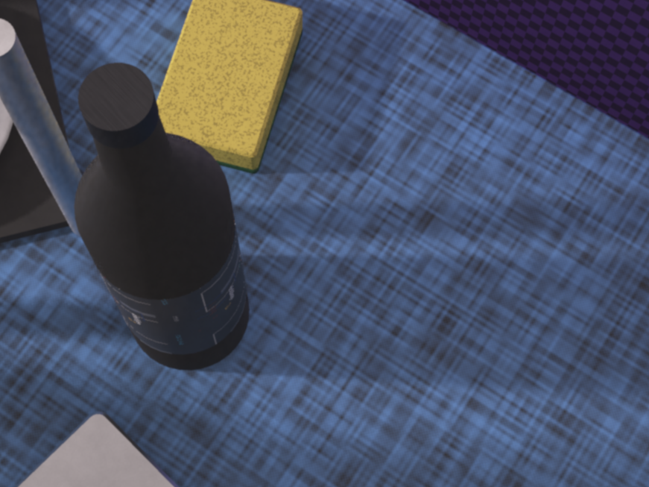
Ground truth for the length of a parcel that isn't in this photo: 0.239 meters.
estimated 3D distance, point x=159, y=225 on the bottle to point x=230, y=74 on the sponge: 0.257 meters
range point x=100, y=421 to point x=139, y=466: 0.037 meters
